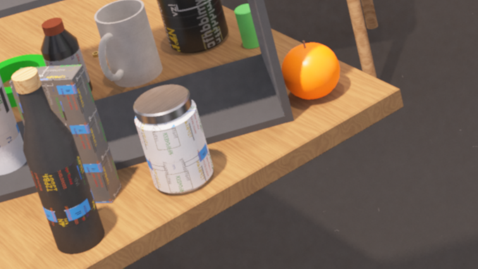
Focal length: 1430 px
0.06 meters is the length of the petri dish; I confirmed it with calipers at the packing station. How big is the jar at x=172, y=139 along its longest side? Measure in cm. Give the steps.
Depth: about 174.0 cm
Edge pixels: (157, 86), (187, 192)
Size in pixels = sqrt((187 - 157)^2 + (192 - 86)^2) = 110 px
Real size = depth * size in pixels / focal length = 174.0 * 110 / 1430 = 13.4 cm
